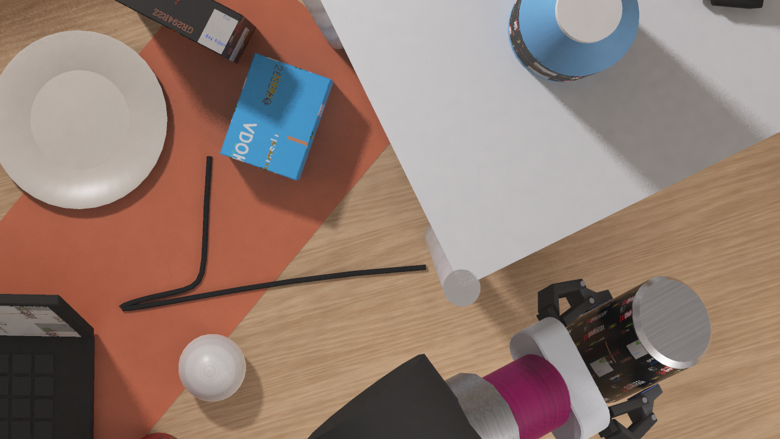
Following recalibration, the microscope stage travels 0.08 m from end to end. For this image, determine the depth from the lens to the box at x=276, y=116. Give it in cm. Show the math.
Physical span ≈ 6.8 cm
Edge pixels: (237, 103), (316, 130)
Span in pixels = √((316 - 237)² + (130 - 103)²) = 83 px
Focal length ≈ 2160 px
Distance = focal length · physical span / span in pixels = 2160 · 6.8 / 83 = 177.0 cm
